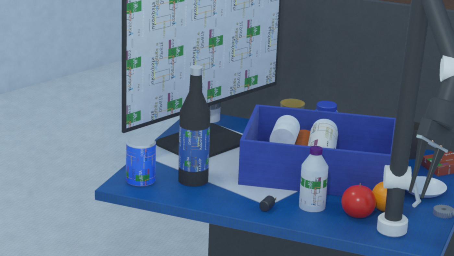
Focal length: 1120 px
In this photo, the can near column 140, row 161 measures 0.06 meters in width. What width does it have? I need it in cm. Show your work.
True size = 6.0 cm (given)
No estimate is needed, so the answer is 6.0 cm.
